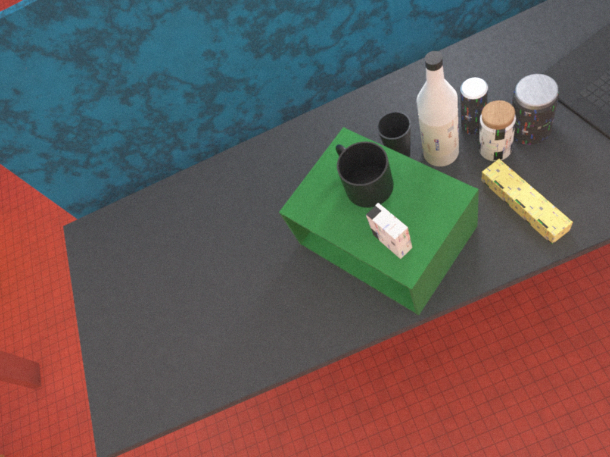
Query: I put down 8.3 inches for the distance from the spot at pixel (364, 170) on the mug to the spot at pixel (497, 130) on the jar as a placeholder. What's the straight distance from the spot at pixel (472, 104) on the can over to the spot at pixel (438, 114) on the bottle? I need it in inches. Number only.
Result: 4.9
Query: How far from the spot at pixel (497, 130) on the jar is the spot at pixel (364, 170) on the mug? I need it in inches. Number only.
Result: 10.7
